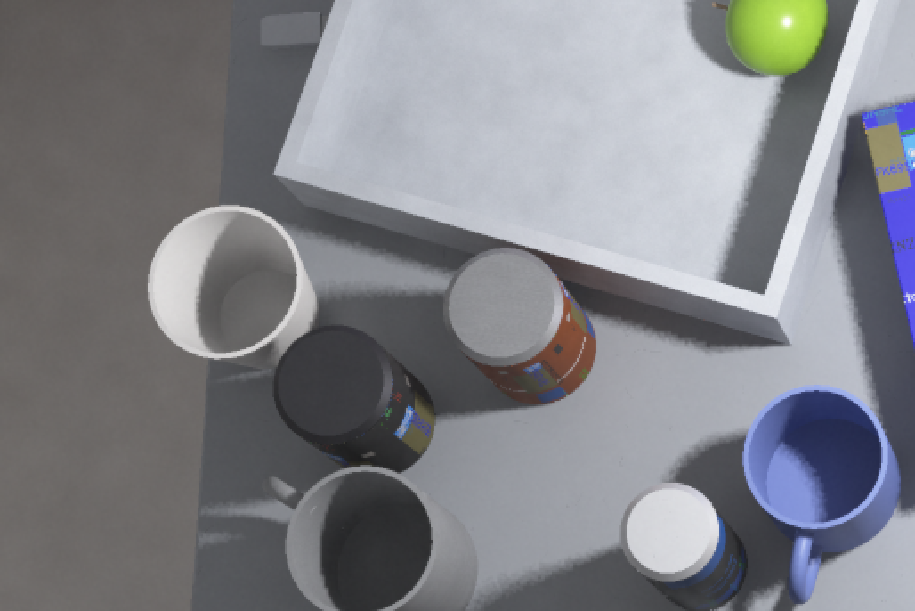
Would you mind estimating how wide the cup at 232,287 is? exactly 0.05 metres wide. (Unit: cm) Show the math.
Real size = 5.0 cm (given)
There's nothing to calculate: the width is 5.0 cm.
